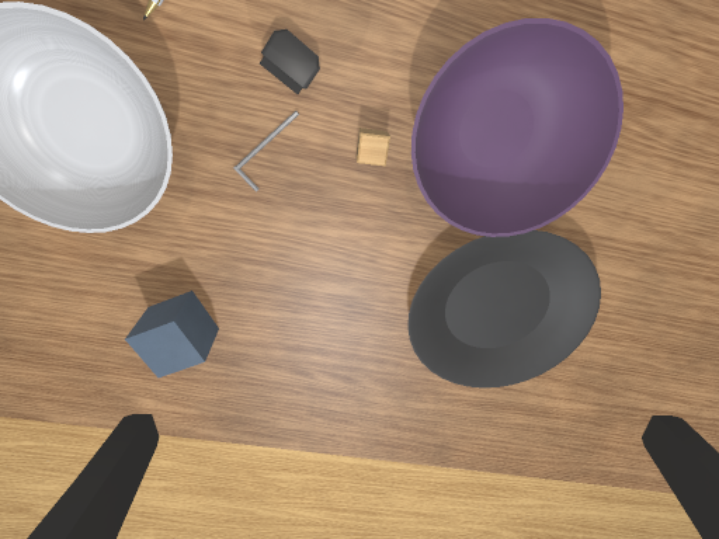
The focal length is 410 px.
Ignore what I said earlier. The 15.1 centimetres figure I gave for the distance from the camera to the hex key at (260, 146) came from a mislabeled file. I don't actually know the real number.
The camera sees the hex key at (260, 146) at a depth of 32.2 centimetres.
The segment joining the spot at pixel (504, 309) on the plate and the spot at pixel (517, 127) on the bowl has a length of 17.7 centimetres.
